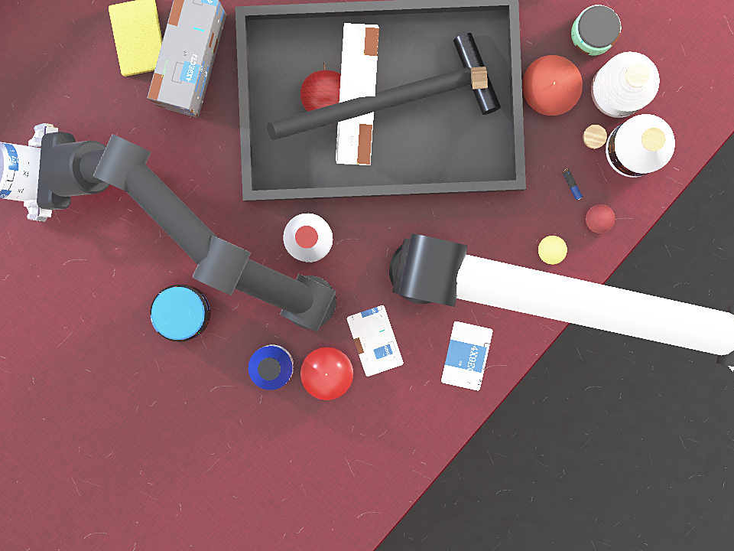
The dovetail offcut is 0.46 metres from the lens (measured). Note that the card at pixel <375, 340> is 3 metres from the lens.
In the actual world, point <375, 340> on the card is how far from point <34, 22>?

0.46 metres.

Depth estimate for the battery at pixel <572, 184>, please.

2.99 metres.

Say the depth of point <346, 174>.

3 metres.

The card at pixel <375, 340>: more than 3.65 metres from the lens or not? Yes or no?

No.

